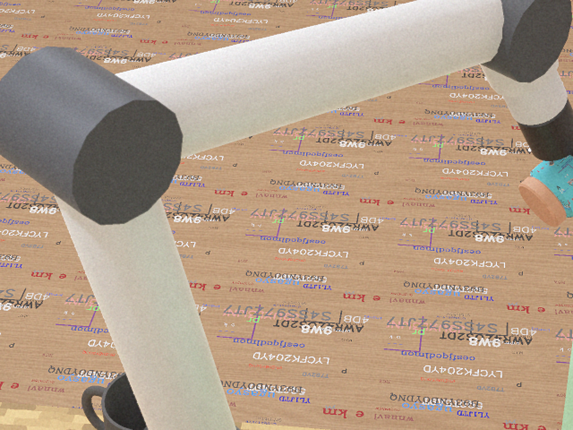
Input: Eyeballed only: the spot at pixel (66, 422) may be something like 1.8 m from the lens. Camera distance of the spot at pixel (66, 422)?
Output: roughly 1.385 m
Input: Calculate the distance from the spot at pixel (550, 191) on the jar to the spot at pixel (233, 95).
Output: roughly 0.517 m
